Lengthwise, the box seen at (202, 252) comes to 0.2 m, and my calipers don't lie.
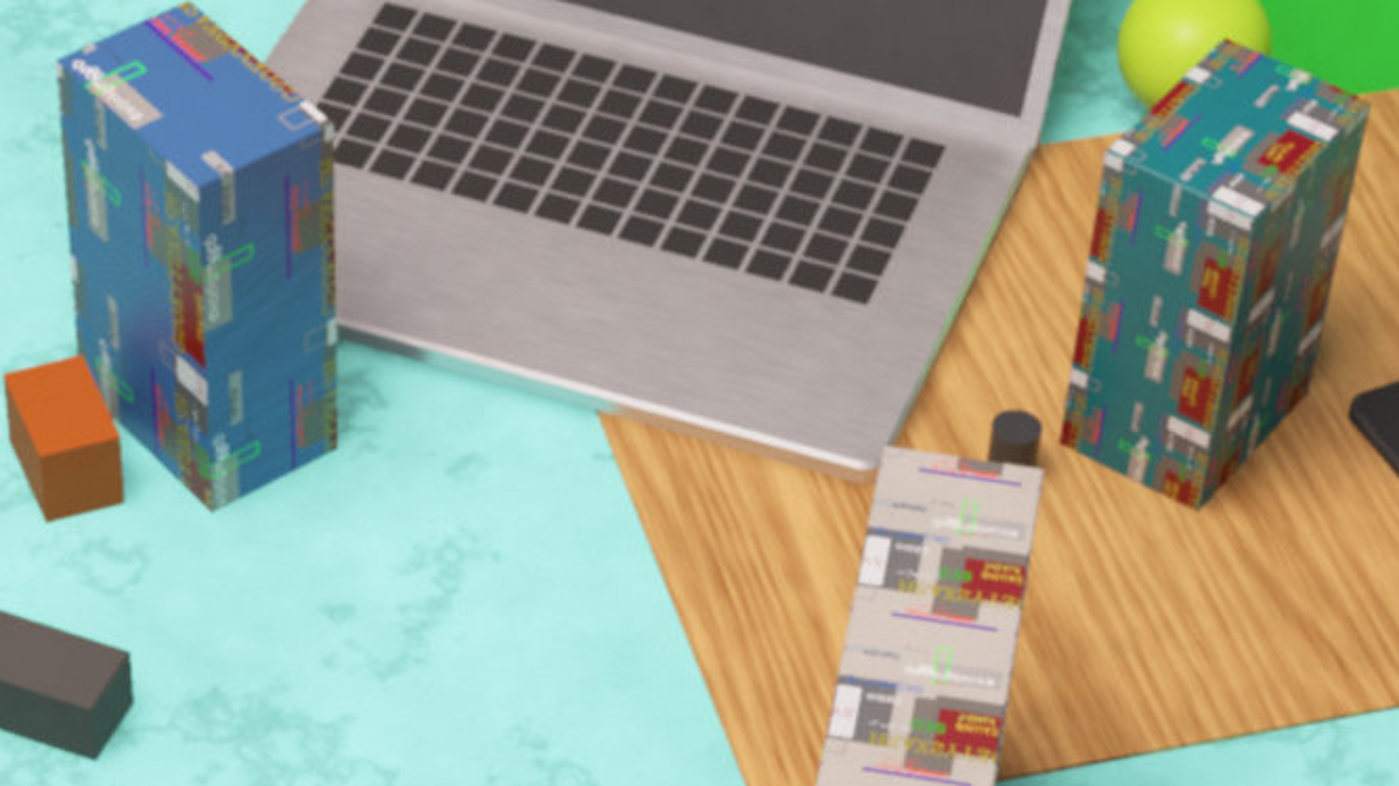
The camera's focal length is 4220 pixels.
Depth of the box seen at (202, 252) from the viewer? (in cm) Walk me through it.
Real span ~ 20.0 cm (given)
Edges: (187, 1), (224, 506)
Span in pixels = sqrt((224 - 187)**2 + (506 - 1)**2) = 506 px
Depth = focal length * real span / span in pixels = 4220 * 20.0 / 506 = 166.8 cm
